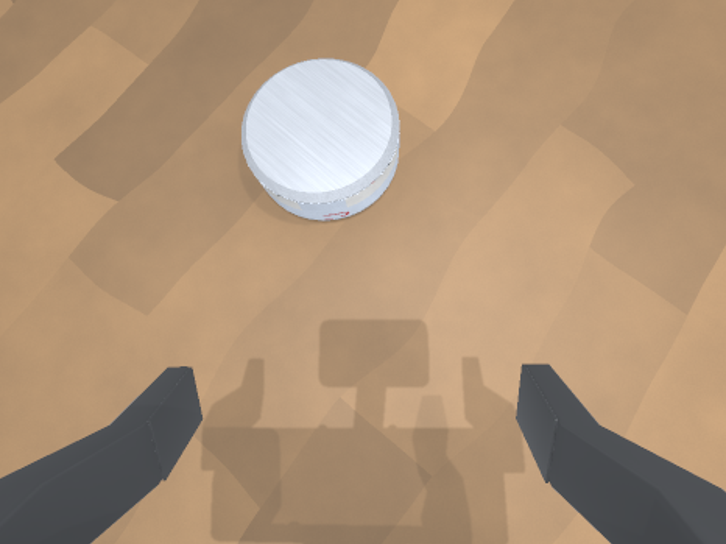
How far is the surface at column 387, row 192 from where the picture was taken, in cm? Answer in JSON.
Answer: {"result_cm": 23.6}
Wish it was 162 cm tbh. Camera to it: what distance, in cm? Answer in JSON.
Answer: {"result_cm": 23.6}
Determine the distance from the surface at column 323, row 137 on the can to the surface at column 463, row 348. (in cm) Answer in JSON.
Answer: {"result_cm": 13.3}
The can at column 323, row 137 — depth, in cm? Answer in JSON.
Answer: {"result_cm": 20.7}
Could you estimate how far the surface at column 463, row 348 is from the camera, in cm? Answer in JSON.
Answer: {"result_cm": 21.5}
